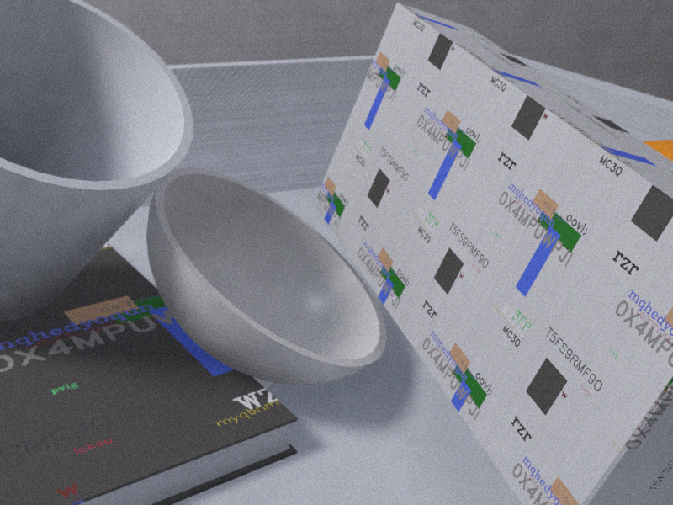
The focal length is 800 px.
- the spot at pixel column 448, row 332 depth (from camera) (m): 0.23
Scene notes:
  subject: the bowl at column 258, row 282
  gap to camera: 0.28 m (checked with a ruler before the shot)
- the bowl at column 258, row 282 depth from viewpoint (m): 0.28
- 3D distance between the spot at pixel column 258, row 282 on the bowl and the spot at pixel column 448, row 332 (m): 0.08
